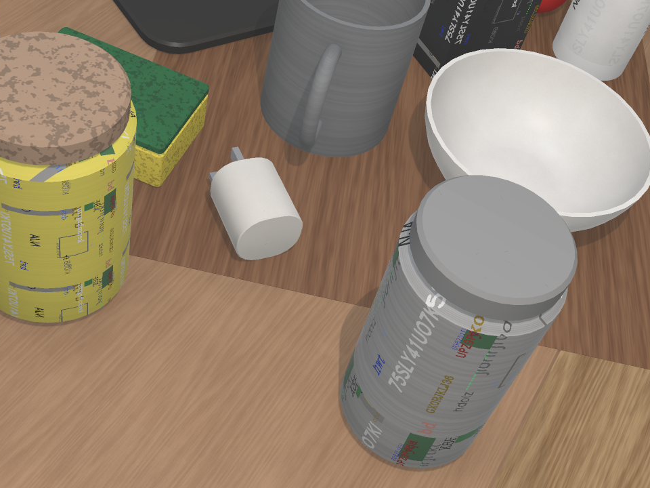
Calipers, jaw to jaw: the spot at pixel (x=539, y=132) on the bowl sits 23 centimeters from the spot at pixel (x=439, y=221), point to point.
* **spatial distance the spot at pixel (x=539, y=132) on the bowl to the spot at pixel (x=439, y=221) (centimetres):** 23
